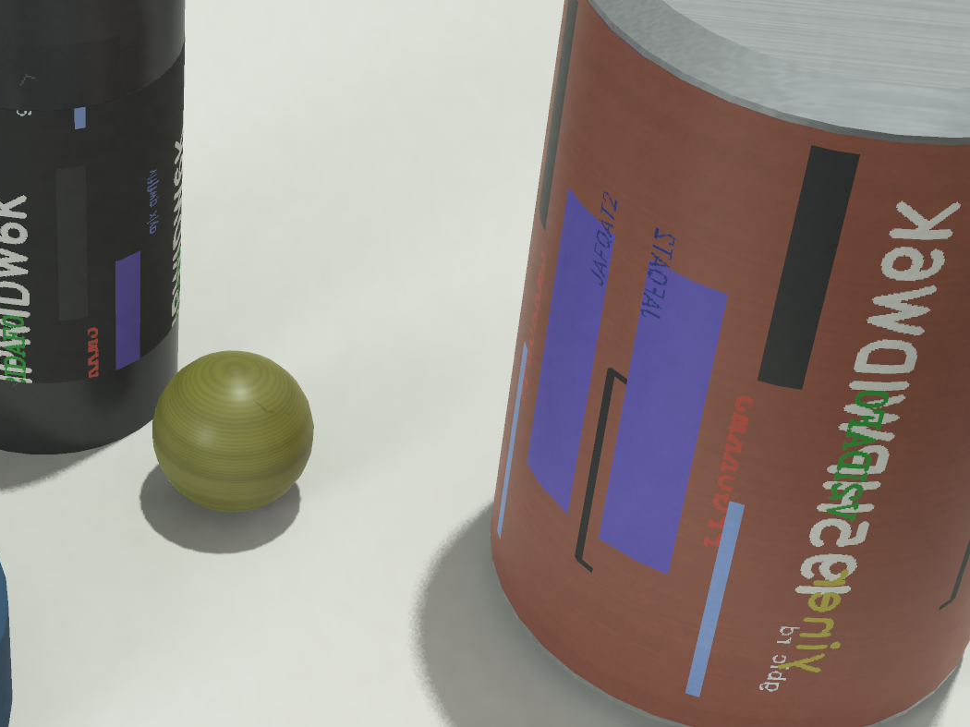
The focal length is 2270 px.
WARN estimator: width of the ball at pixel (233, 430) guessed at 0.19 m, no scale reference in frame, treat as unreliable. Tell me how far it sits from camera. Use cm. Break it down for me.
True size ≈ 2.4 cm
Endpoints: (175, 488), (289, 374)
Size in the image = √((289 - 175)² + (488 - 374)²) = 161 px
Distance = focal length · true size / size in the image = 2270 · 2.4 / 161 = 33.8 cm
